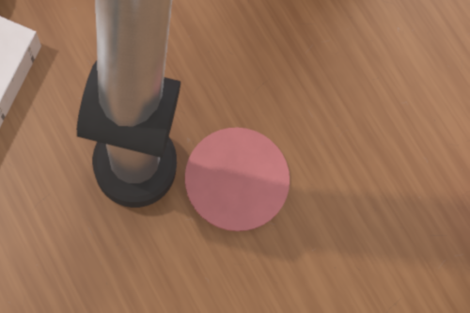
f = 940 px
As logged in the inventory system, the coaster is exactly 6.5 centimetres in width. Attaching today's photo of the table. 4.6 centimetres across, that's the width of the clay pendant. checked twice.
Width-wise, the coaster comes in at 6.5 centimetres.
